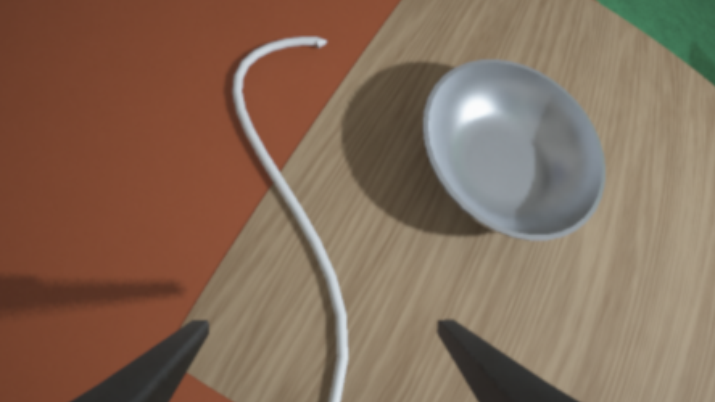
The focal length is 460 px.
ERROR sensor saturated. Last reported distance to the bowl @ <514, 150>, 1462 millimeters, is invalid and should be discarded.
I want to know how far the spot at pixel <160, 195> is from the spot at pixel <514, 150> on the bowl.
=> 231 millimeters
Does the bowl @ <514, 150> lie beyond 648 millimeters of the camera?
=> nope
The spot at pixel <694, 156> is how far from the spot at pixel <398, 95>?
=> 275 millimeters
